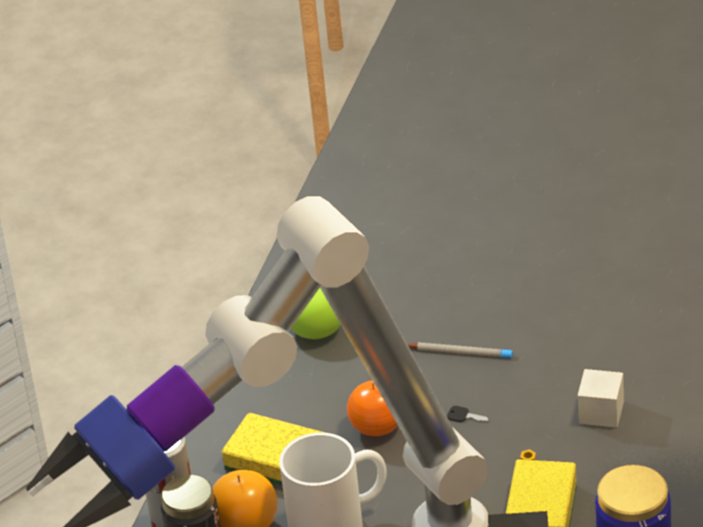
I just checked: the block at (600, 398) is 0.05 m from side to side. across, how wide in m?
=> 0.05
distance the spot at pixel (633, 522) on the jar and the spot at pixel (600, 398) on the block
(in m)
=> 0.24
